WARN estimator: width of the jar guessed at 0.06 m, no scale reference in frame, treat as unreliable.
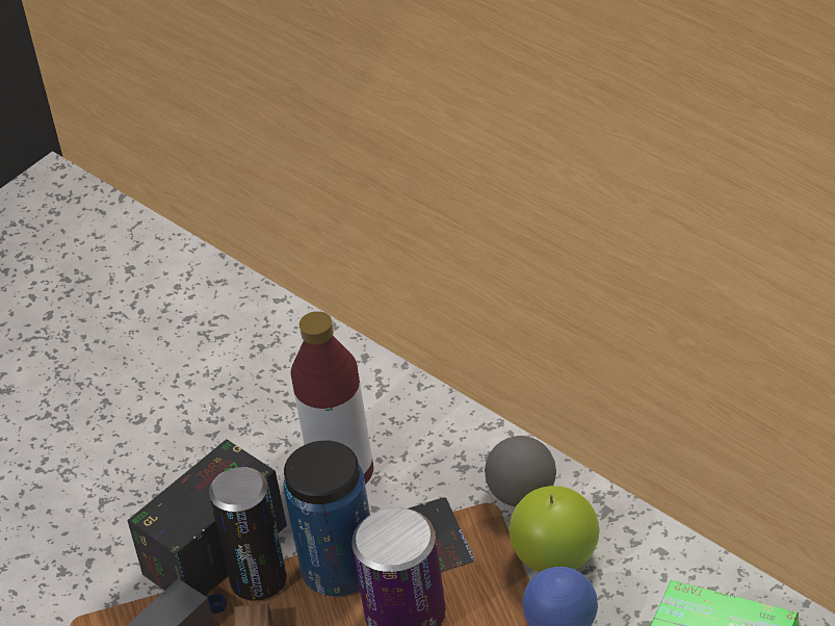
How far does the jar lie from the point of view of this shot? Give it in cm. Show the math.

True size ≈ 7.0 cm
Endpoints: (292, 525), (368, 510)
Size in the image = √((368 − 292)² + (525 − 510)²) = 77 px
Focal length ≈ 2480 px
Depth = focal length × true size ÷ size in the image = 2480 × 7.0 ÷ 77 = 225.5 cm
